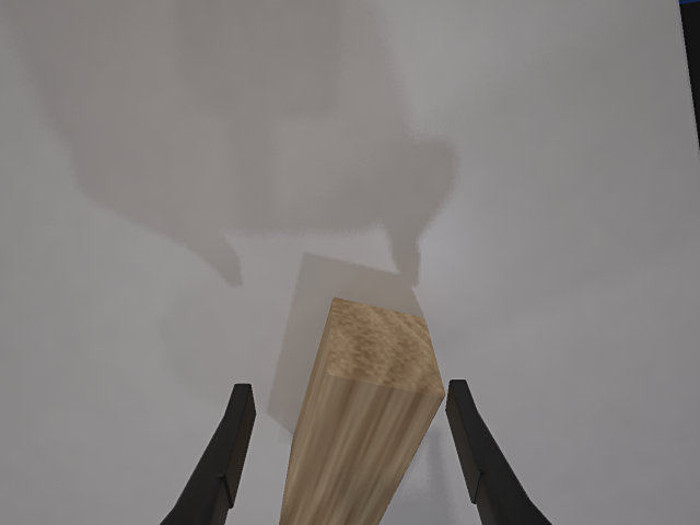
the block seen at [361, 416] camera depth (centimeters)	14
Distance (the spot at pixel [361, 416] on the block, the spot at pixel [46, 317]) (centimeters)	15
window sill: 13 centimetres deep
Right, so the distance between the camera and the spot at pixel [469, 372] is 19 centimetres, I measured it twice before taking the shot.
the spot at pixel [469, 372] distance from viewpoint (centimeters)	19
